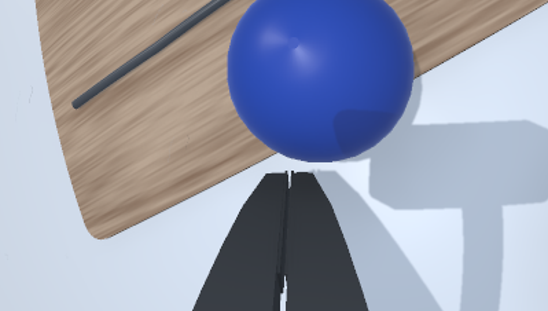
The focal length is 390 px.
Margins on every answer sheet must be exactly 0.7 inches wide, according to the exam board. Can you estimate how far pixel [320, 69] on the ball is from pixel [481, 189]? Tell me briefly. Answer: roughly 3.3 inches
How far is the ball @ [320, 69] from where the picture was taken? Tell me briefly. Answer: Roughly 3.6 inches.
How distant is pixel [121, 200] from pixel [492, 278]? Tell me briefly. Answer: I get 6.5 inches.
